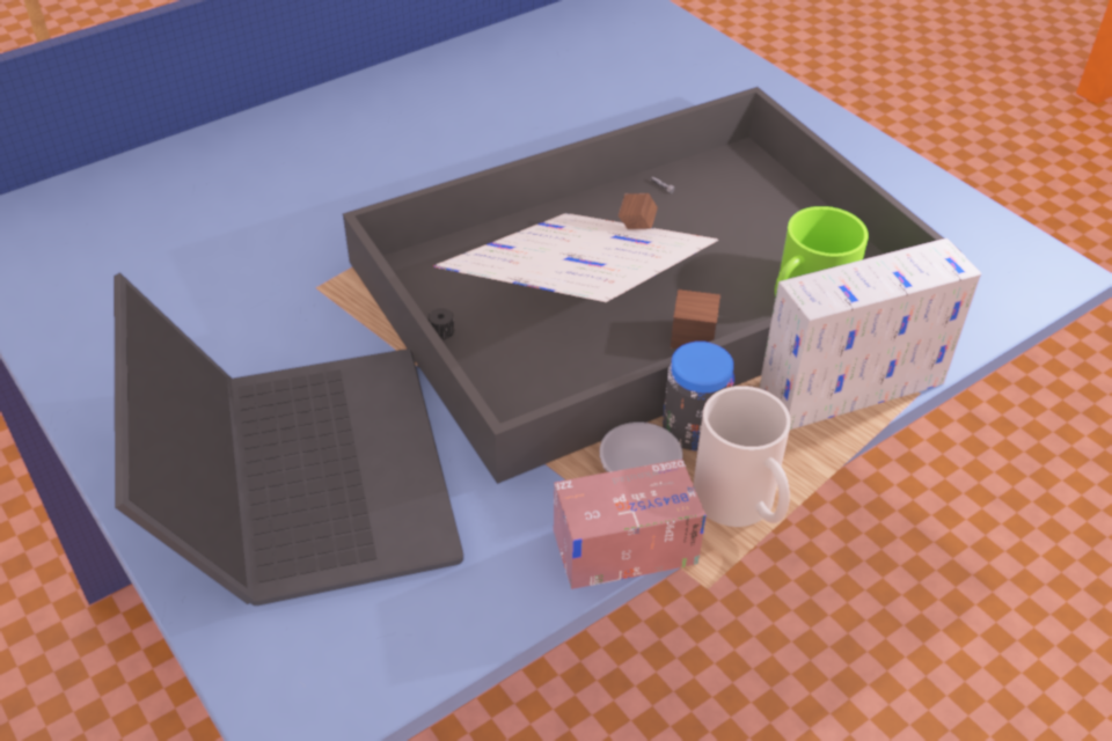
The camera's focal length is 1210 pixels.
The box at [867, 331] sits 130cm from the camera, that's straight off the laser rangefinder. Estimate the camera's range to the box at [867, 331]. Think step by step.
Distance from the camera = 130.0 cm (your figure)
No estimate is needed, so the answer is 130.0 cm.
